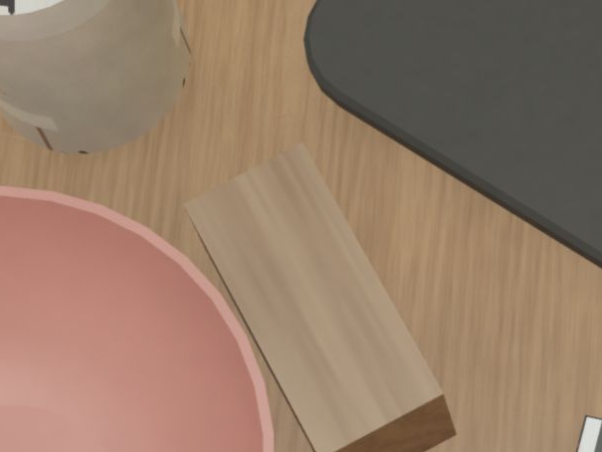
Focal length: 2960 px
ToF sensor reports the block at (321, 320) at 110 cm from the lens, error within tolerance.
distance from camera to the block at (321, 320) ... 110 cm
